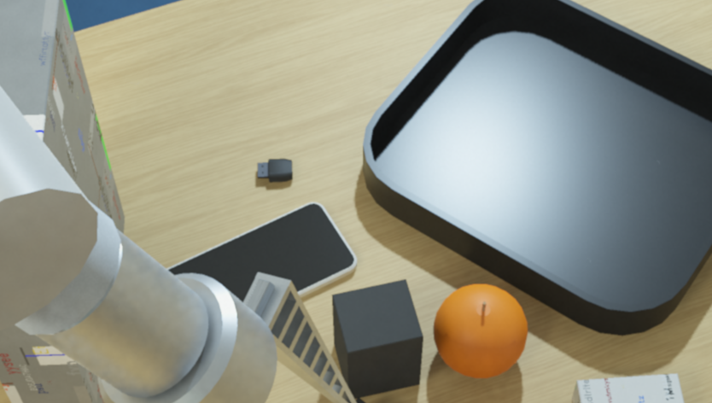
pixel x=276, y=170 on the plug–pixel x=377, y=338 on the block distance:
21.4 cm.
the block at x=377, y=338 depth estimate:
92.3 cm.
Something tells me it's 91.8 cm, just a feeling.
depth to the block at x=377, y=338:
92.3 cm.
